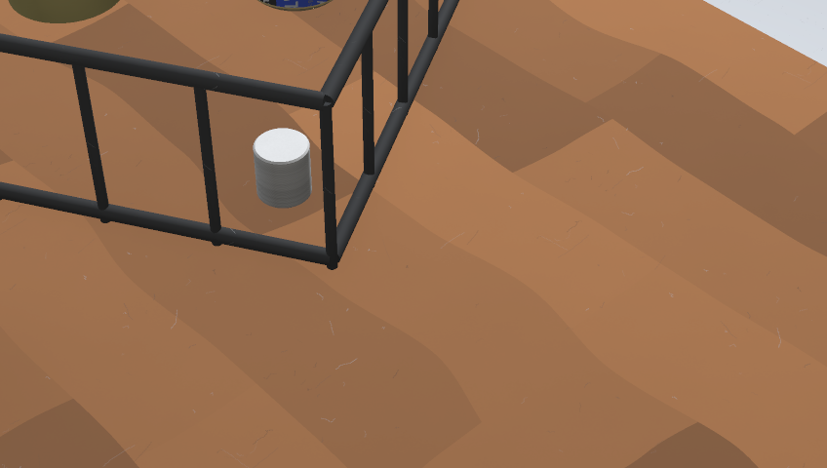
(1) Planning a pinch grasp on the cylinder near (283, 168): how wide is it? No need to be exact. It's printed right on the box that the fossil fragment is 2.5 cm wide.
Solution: roughly 2 cm
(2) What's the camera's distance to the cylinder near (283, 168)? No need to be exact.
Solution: roughly 63 cm
